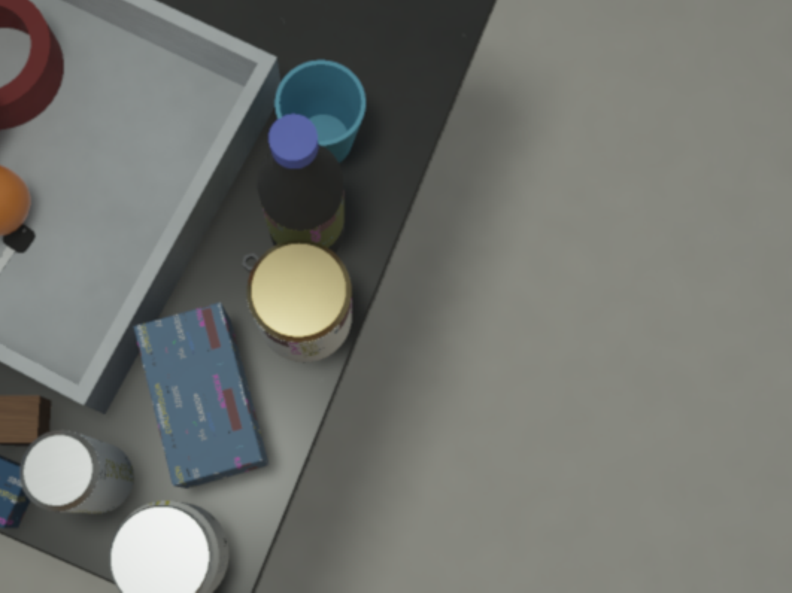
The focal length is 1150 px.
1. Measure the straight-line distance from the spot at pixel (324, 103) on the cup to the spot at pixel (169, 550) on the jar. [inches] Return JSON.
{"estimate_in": 14.6}
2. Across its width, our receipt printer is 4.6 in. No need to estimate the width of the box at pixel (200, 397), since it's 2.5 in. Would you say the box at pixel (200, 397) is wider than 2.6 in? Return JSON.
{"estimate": false}
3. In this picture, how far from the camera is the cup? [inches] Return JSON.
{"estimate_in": 34.1}
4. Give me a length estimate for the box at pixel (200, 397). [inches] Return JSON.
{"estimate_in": 4.5}
